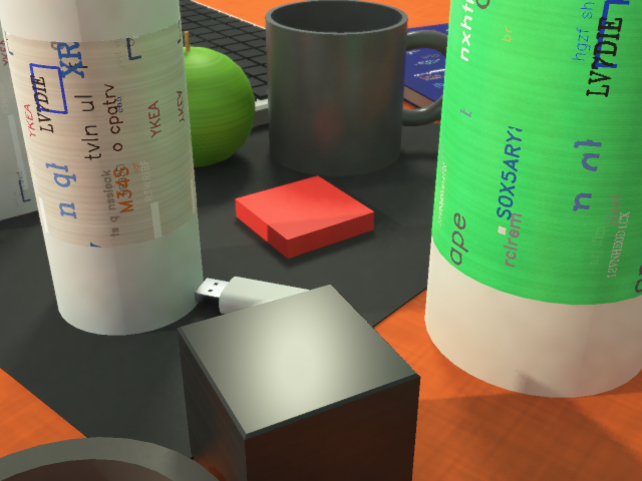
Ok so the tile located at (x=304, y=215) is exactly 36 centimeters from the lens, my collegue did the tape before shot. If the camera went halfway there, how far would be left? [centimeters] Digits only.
18
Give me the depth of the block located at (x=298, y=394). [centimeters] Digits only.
19.4
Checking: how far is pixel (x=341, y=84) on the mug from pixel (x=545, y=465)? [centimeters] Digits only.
22.3
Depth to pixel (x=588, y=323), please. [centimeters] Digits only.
25.1
